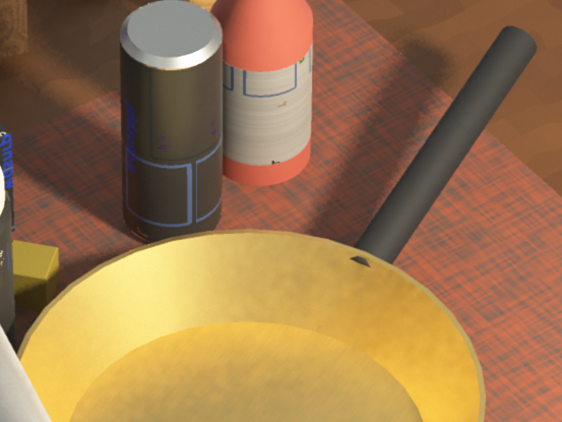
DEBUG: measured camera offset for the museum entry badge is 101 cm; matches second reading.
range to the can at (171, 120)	265 cm
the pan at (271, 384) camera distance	264 cm
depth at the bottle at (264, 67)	269 cm
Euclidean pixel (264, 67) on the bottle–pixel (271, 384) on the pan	17 cm
